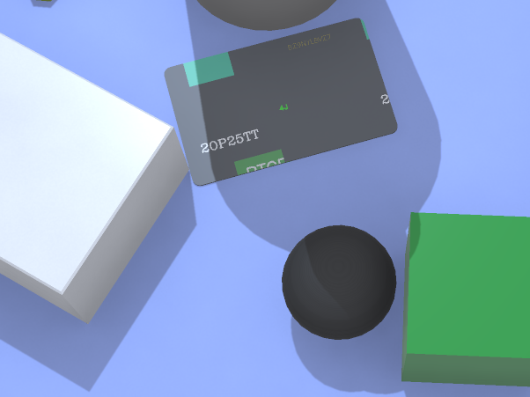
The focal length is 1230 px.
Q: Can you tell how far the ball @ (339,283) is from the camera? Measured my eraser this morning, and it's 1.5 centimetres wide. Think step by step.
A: Real span ~ 4.2 cm
Edge pixels: (282, 282), (395, 282)
Apparent span = 395 - 282 = 113 px
Depth = focal length * real span / apparent span = 1230 * 4.2 / 113 = 45.7 cm
